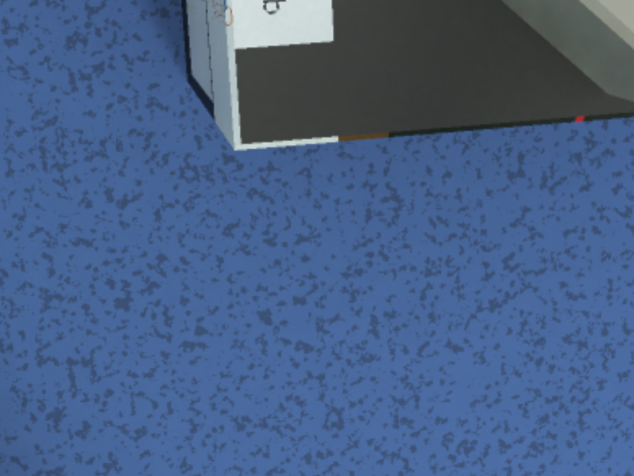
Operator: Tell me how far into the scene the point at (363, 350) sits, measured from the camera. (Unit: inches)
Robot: 10.9 inches.
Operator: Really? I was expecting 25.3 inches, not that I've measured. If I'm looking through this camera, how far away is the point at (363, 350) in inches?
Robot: 10.9 inches.
